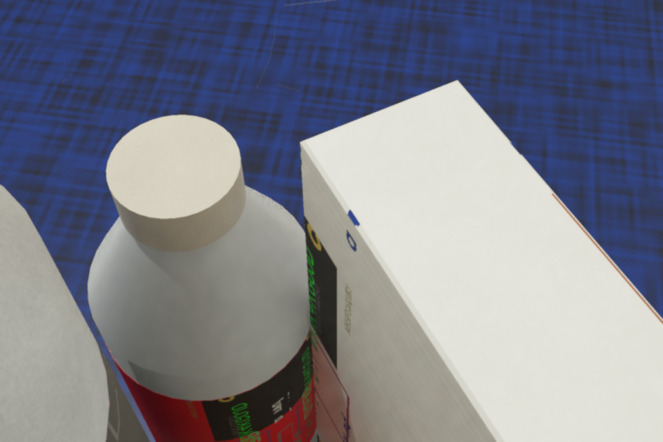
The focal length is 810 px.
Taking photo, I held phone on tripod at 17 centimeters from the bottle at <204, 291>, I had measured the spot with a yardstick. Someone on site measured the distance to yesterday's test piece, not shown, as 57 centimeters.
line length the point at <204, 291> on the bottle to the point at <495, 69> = 23.5 centimeters
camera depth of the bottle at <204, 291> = 17 centimeters
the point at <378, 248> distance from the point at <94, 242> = 20.8 centimeters
